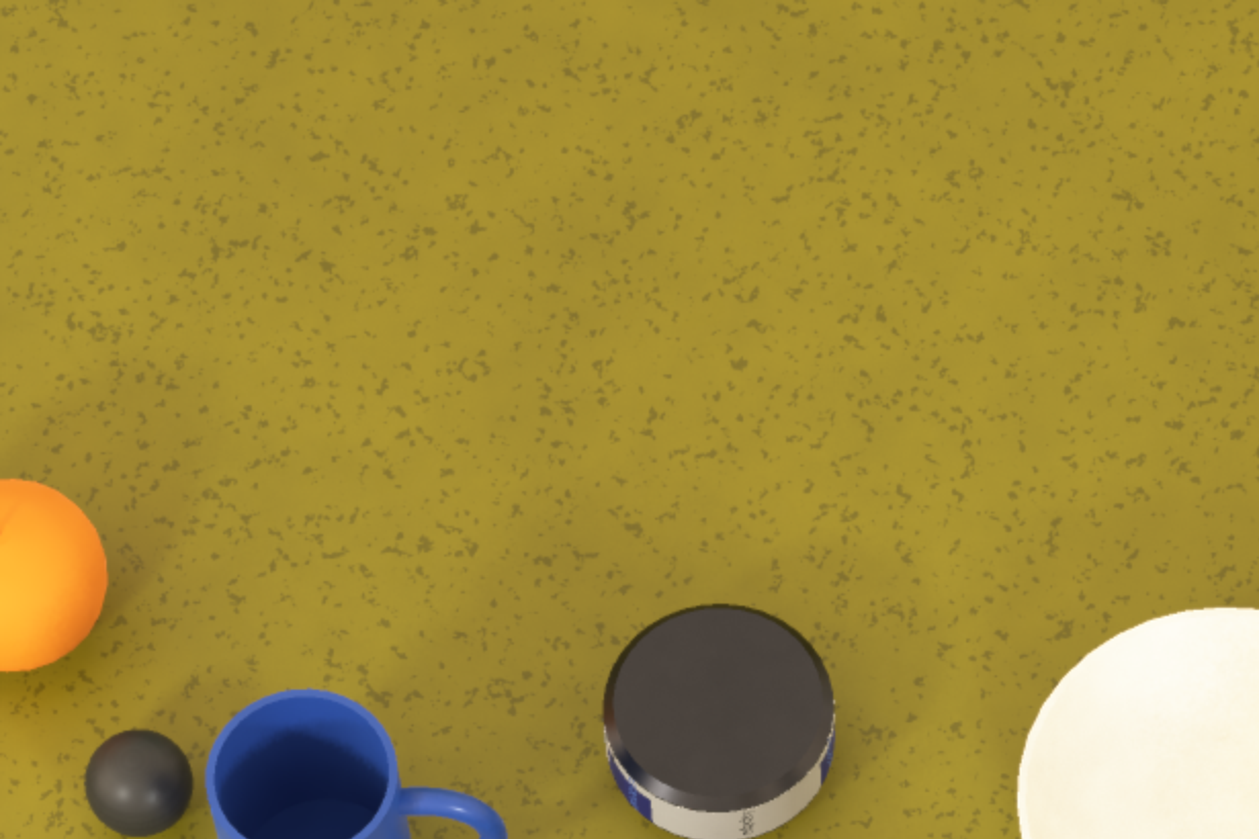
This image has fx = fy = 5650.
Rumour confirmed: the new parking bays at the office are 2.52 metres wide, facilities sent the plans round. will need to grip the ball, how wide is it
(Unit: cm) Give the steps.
Distance from the camera ≈ 206.5 cm
Endpoints: (90, 806), (186, 759)
Size in pixels = √((186 - 90)² + (806 - 759)²) = 107 px
Real size = distance from the camera · size in pixels / focal length = 206.5 · 107 / 5650 = 3.9 cm
